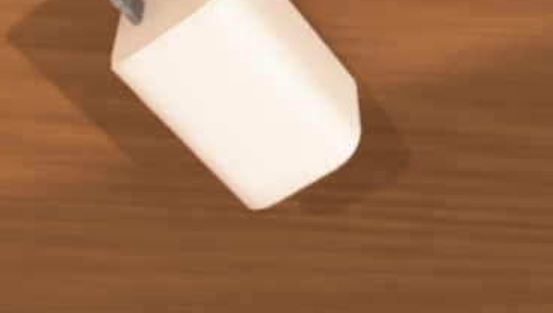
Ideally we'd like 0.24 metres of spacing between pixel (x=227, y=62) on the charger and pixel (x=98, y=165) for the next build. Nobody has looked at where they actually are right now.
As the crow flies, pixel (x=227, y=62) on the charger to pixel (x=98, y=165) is 0.057 metres.
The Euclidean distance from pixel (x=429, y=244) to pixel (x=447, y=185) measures 0.017 metres.
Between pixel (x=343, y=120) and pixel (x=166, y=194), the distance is 0.054 metres.
